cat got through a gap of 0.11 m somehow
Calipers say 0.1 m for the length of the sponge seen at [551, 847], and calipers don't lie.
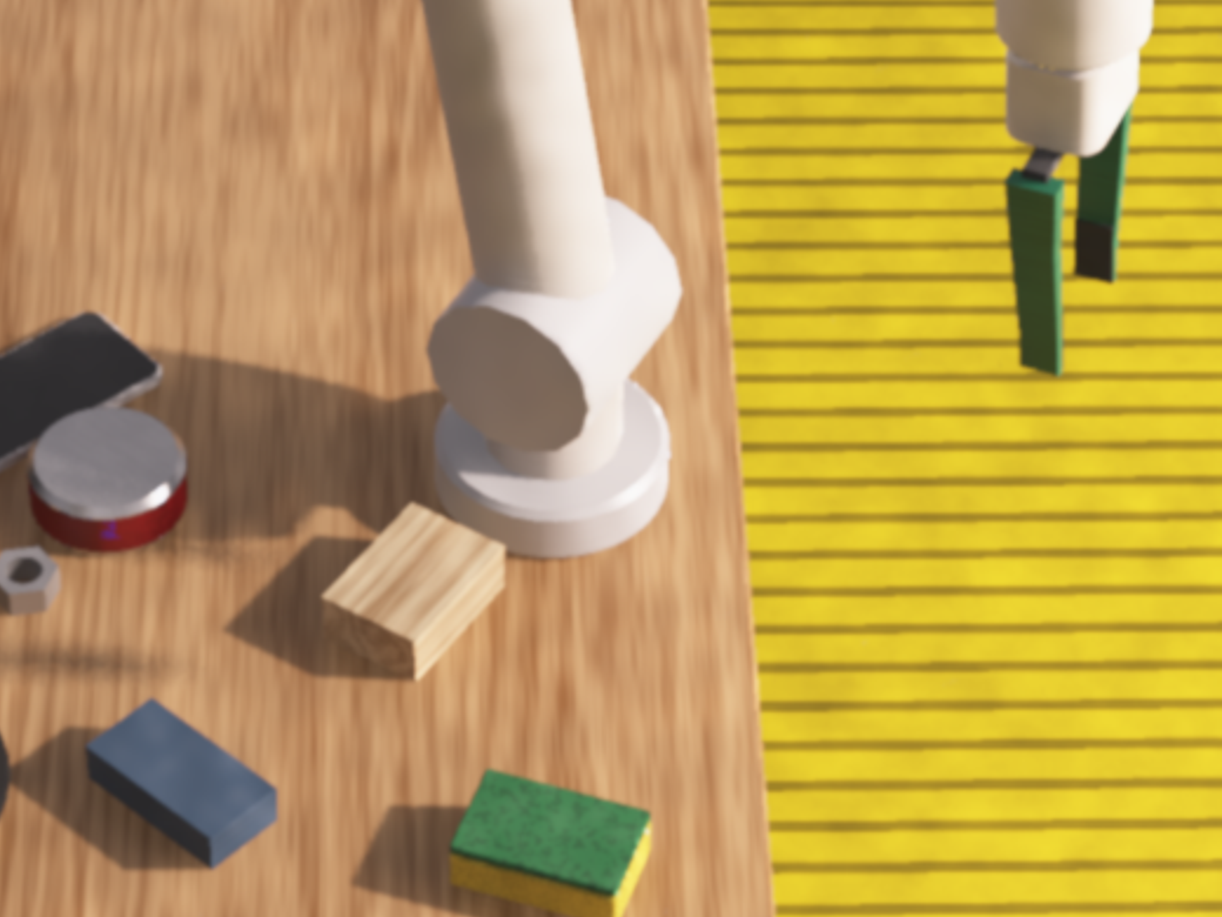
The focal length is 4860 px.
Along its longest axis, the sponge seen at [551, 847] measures 0.1 m.
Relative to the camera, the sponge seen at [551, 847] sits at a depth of 2.6 m.
